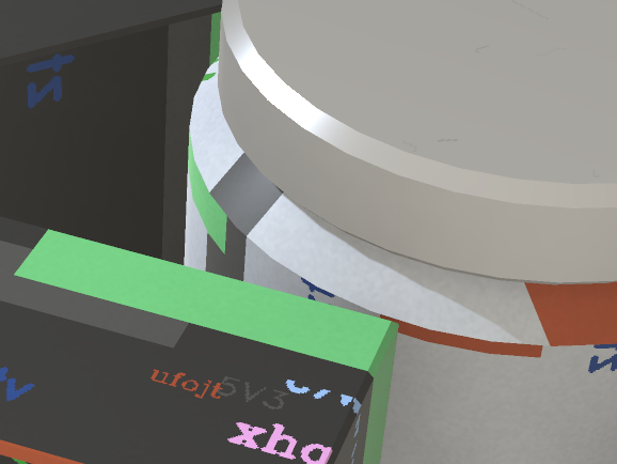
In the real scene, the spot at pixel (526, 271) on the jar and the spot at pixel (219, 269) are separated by 0.04 m, point to point.
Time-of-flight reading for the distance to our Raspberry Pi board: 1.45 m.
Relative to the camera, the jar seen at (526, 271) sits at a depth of 0.21 m.
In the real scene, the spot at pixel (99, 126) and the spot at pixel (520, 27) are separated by 0.08 m, point to point.
